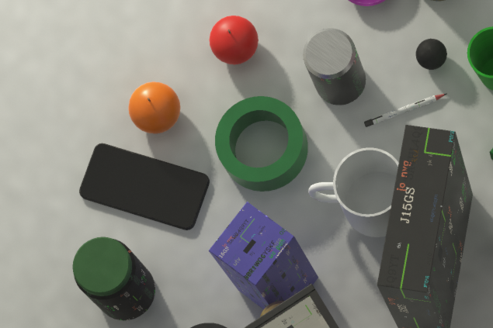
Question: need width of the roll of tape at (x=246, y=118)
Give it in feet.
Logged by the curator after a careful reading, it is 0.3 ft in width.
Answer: 0.3 ft

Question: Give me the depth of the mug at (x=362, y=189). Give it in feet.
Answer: Around 8.4 ft

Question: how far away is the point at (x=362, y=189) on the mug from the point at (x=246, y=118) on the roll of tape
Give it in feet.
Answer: Around 0.5 ft

